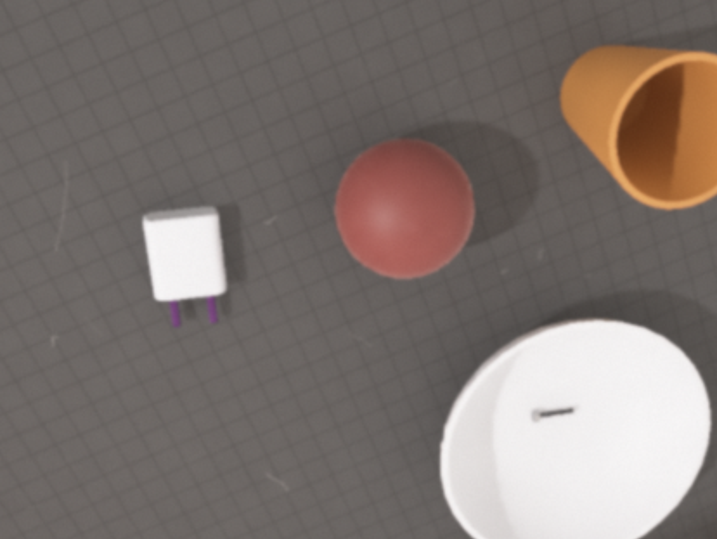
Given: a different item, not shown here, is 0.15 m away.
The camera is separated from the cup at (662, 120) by 0.5 m.
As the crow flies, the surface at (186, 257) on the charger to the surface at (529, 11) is 0.206 m.
